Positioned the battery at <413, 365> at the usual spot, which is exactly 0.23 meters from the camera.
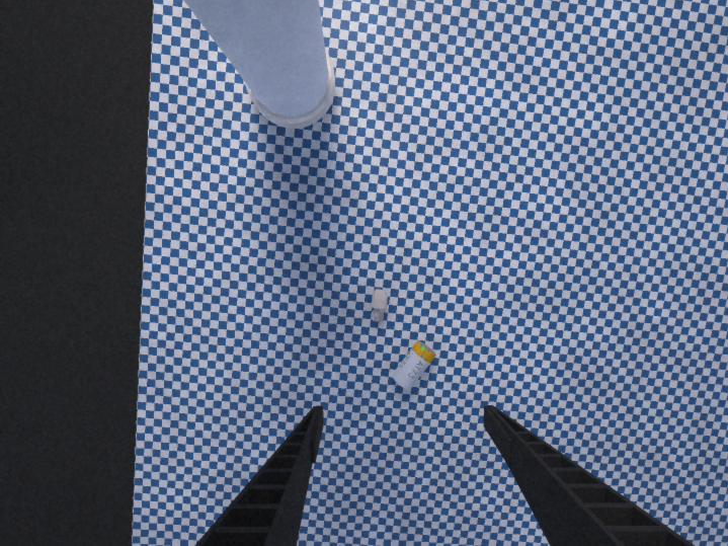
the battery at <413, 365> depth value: 0.23 meters
